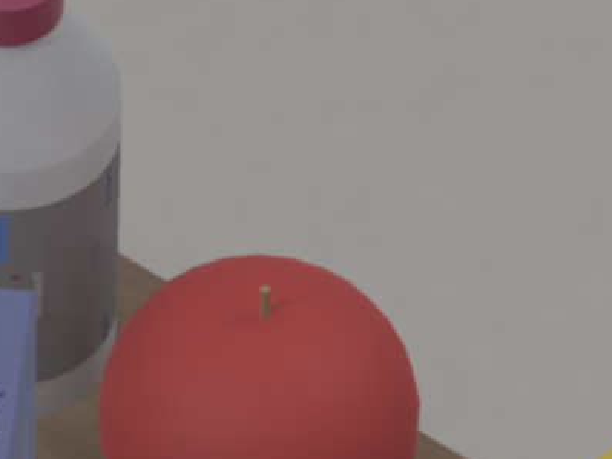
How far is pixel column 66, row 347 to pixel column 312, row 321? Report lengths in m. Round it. 0.1
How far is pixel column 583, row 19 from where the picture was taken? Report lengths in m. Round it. 2.7
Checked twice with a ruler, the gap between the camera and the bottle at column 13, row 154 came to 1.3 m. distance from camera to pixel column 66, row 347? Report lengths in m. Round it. 1.4
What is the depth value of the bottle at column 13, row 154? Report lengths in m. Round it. 1.3
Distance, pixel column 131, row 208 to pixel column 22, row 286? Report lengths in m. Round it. 1.2
